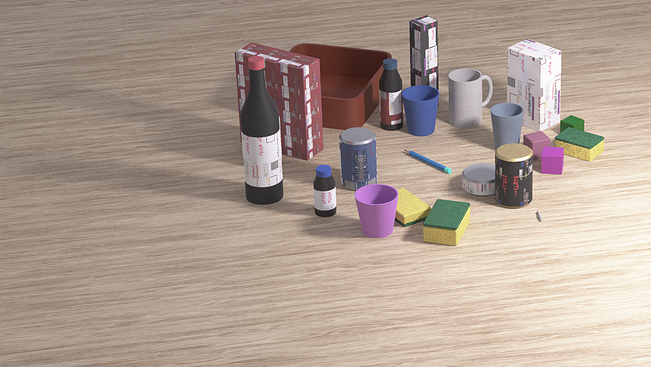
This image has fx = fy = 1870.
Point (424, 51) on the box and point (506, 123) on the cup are 28 centimeters apart.
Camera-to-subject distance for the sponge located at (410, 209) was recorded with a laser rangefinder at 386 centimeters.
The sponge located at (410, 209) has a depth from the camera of 386 centimeters.
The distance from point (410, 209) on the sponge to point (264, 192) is 32 centimeters.
